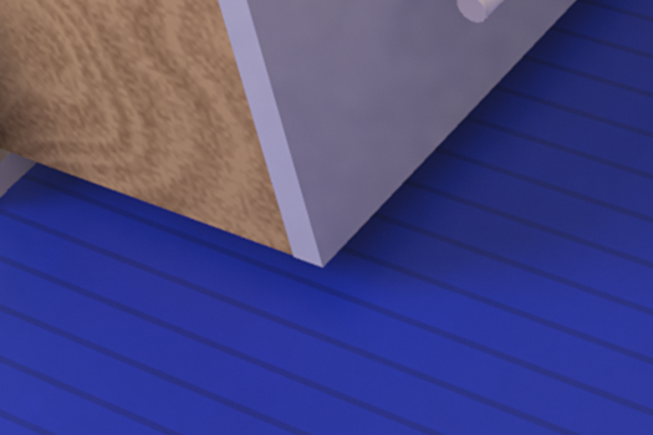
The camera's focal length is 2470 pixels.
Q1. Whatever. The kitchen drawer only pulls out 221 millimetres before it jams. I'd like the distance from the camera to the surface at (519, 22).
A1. 842 millimetres

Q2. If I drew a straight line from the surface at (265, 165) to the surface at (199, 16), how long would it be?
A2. 57 millimetres

